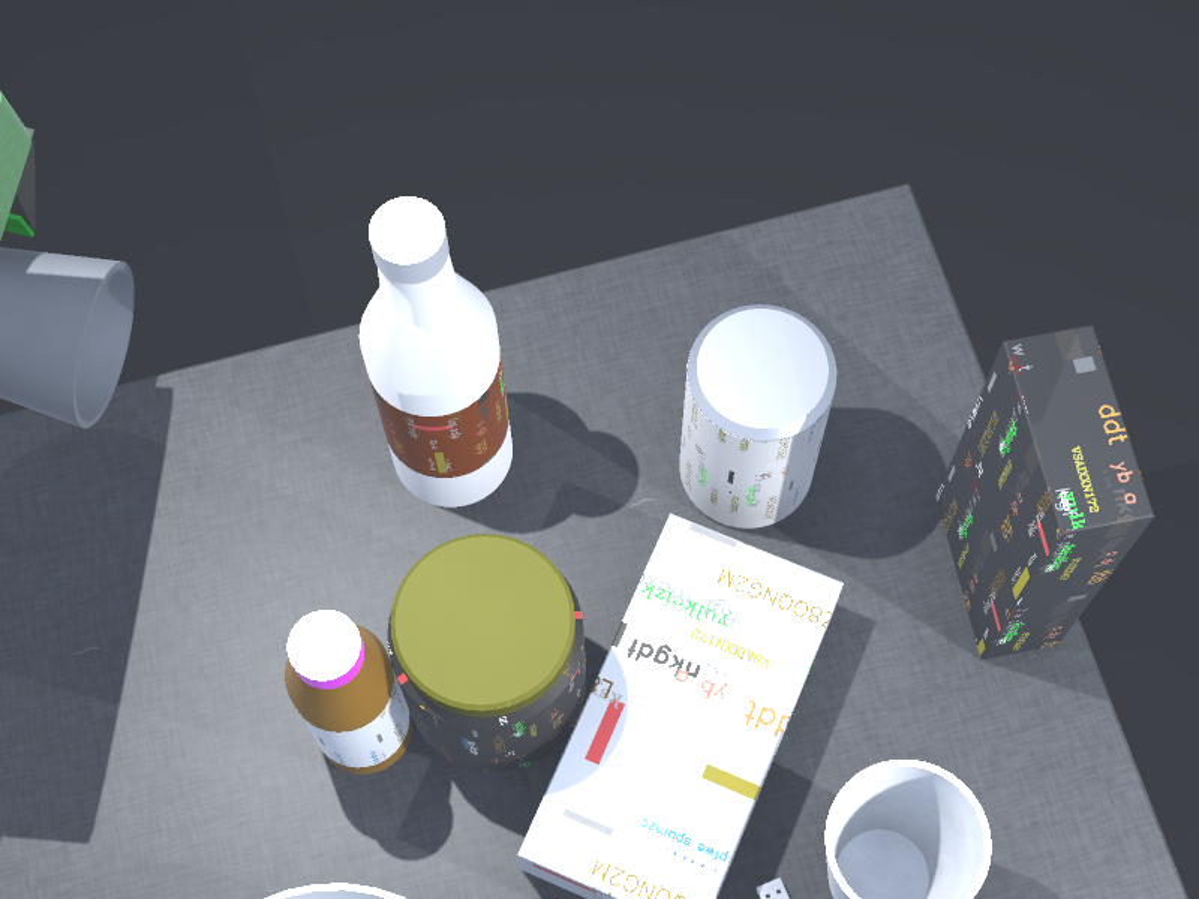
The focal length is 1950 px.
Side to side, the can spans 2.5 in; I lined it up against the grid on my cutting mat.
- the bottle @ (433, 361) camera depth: 32.2 in
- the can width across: 2.5 in
